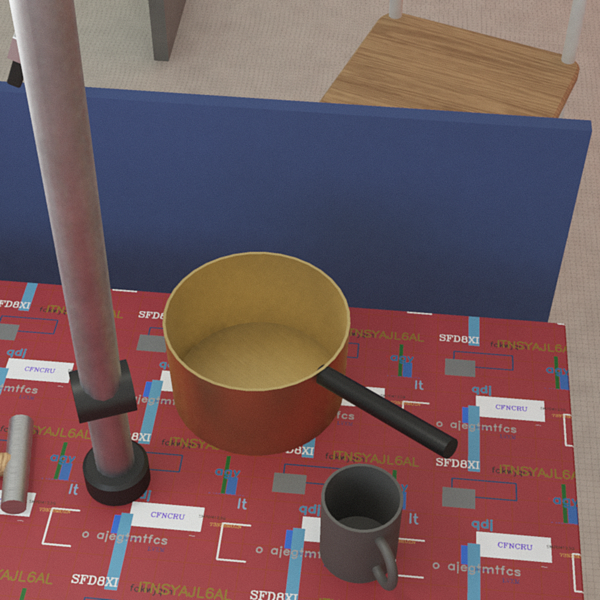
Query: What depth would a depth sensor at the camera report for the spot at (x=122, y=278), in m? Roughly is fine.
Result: Close to 1.7 m.
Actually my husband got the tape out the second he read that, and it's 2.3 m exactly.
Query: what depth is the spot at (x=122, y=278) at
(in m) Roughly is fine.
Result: From what you told me, 2.3 m.
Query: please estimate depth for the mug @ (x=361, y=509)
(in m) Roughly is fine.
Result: That's 1.7 m.
